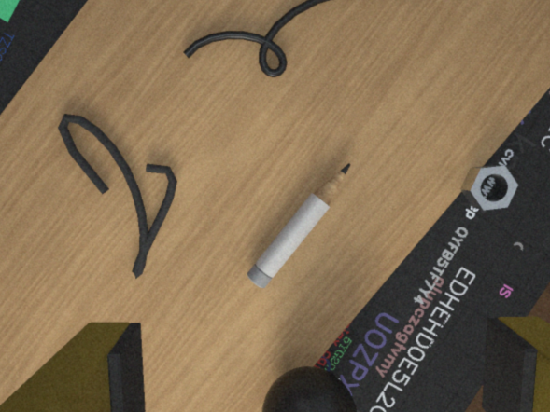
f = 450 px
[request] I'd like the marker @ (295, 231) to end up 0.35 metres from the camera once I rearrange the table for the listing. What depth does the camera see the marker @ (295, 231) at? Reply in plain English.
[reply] Depth: 0.27 metres.
